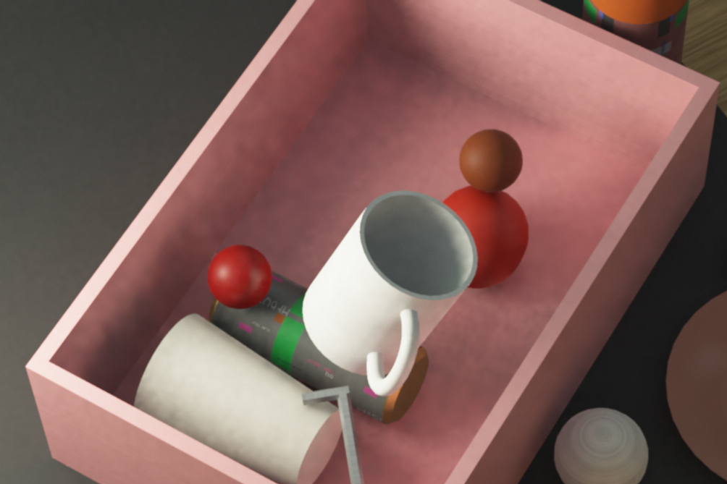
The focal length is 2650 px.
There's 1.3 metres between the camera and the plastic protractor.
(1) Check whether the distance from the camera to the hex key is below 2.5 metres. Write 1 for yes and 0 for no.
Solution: 1
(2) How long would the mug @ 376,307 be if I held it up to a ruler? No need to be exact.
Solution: 0.1 metres
